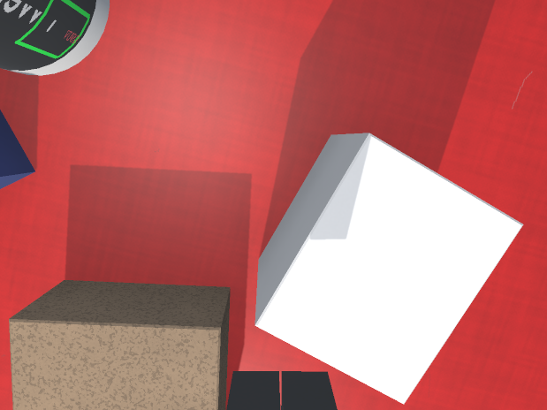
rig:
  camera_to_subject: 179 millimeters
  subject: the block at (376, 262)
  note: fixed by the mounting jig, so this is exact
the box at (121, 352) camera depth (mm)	224
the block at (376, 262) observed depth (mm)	179
